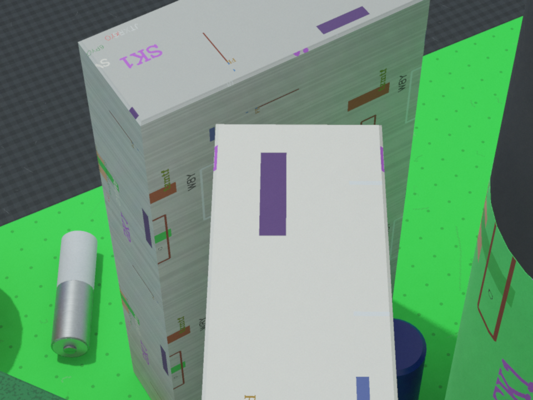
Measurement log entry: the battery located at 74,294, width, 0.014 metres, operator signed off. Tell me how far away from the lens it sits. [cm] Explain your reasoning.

True size = 1.4 cm, as given
Endpoints: (56, 292), (92, 295)
Apparent size = sqrt((92 - 56)^2 + (295 - 292)^2) = 36 px
Focal length ≈ 1270 px
Distance = focal length * true size / apparent size = 1270 * 1.4 / 36 = 49.4 cm
